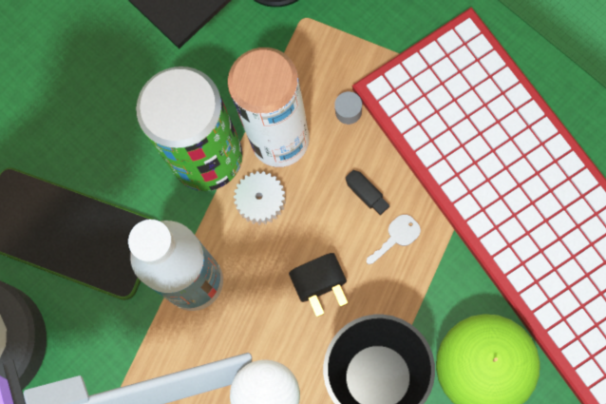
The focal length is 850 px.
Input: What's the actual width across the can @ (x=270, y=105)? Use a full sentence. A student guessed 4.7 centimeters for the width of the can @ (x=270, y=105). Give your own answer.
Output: In reality, the can @ (x=270, y=105) is 5.1 centimeters wide.
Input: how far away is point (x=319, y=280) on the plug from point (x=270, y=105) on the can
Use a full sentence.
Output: The Euclidean distance from point (x=270, y=105) on the can to point (x=319, y=280) on the plug measures 15.9 centimeters.
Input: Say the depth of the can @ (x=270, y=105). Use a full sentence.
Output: The z-distance from the camera to the can @ (x=270, y=105) is 63.2 centimeters.
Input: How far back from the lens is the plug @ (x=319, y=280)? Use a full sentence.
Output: Measured from the camera, the plug @ (x=319, y=280) is 71.7 centimeters away.
